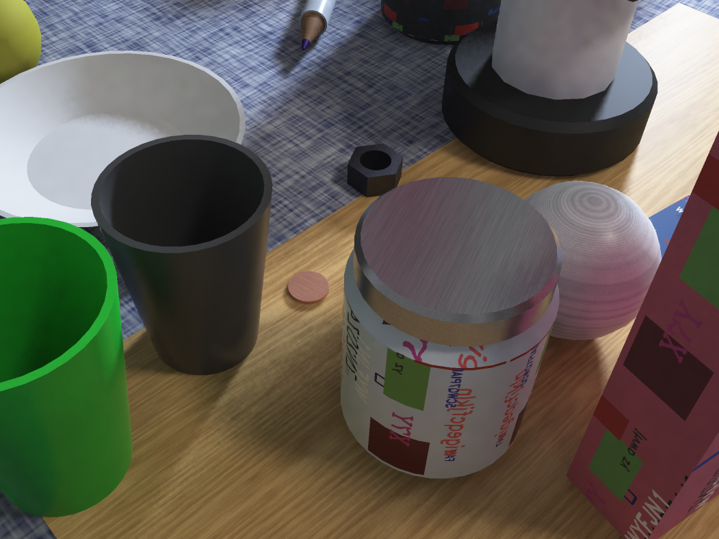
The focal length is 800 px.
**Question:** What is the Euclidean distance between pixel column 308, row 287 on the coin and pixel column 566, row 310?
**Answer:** roughly 11.7 centimetres

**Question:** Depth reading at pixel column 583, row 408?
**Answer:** Estimated at 33 centimetres.

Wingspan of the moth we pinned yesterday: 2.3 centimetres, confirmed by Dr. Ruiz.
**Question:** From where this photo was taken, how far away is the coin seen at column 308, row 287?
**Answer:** Its depth is about 36.8 centimetres.

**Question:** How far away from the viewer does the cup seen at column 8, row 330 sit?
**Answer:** Depth: 28.5 centimetres.

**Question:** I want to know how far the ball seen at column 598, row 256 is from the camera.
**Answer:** Somewhere near 30.8 centimetres.

